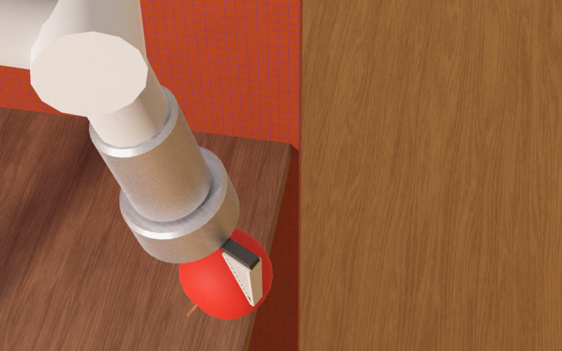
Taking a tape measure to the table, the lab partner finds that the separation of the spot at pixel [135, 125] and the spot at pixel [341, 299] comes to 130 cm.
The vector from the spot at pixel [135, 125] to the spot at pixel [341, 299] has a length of 130 cm.
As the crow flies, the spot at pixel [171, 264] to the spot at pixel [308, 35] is 122 cm.
